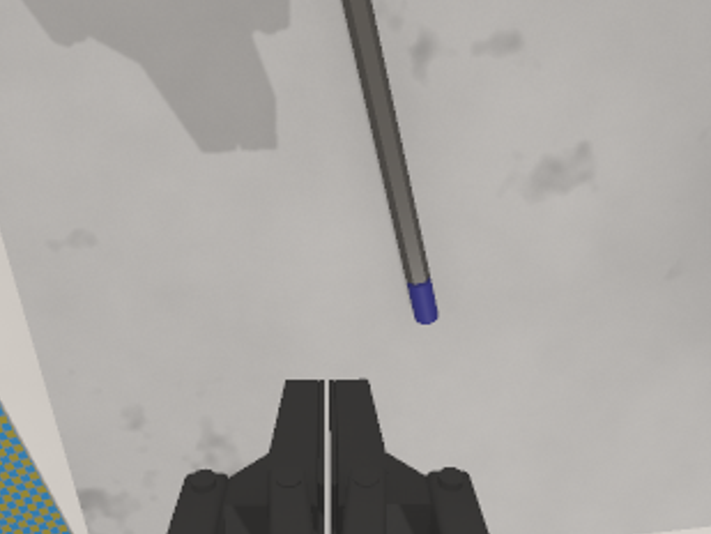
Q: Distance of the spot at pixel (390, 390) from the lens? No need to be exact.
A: 24 centimeters
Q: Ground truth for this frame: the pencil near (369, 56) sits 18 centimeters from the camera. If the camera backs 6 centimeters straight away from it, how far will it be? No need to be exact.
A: 24 centimeters
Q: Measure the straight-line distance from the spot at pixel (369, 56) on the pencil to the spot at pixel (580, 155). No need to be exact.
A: 7 centimeters
